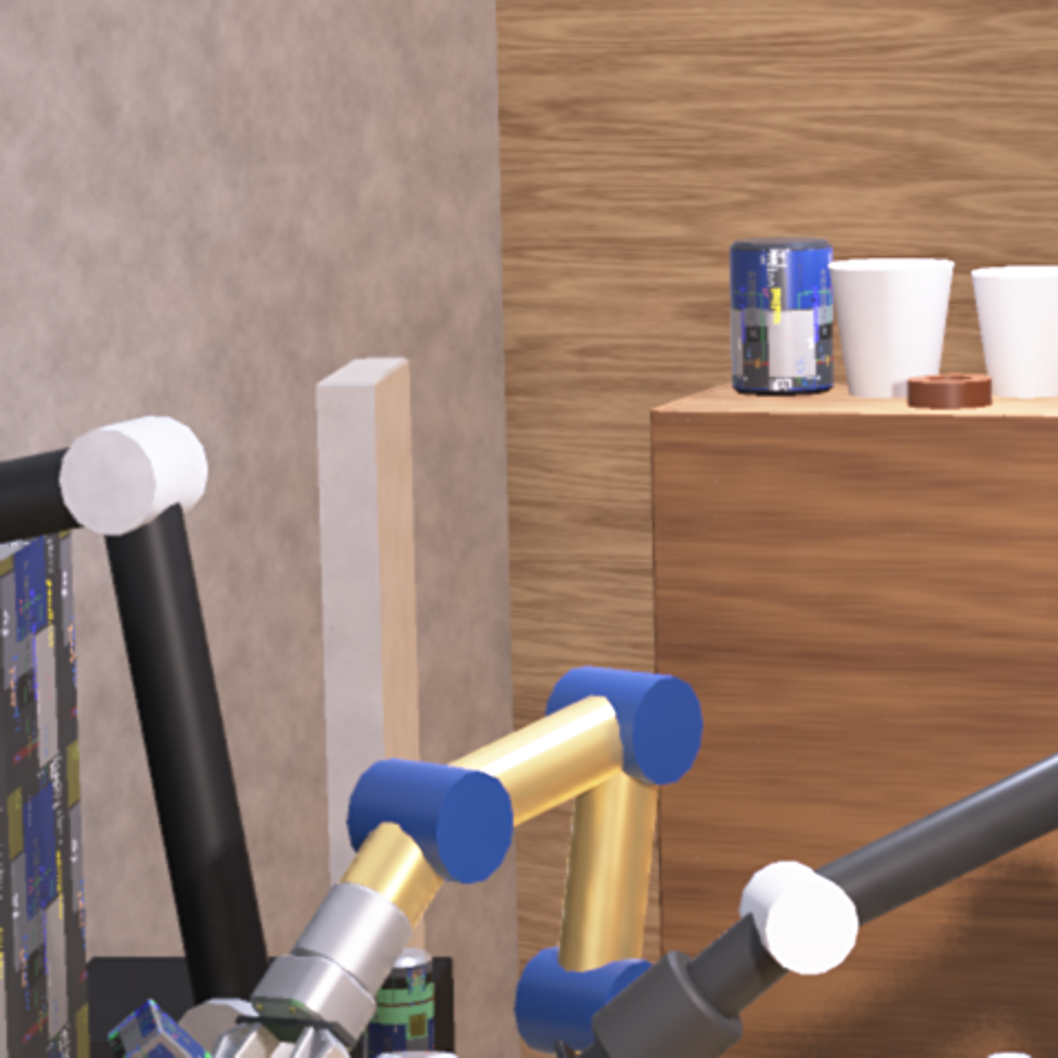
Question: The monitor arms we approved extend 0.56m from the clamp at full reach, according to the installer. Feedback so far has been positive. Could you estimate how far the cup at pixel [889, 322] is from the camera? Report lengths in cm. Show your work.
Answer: Actual size: about 7.4 cm
Endpoints: (840, 329), (944, 329)
Size in pixels = 944 - 840 = 104 px
Focal length: about 4900 px
Depth = focal length * actual size / size in pixels = 4900 * 7.4 / 104 = 348.7 cm
